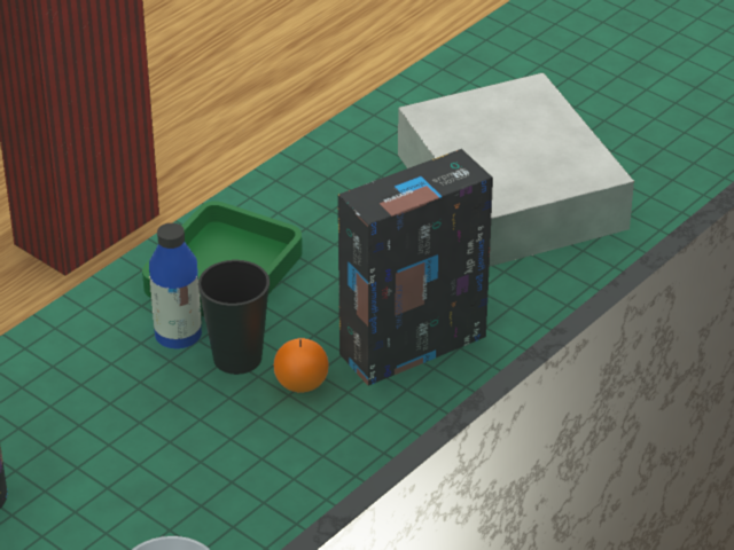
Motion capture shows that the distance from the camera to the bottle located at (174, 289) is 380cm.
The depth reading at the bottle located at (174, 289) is 380cm.
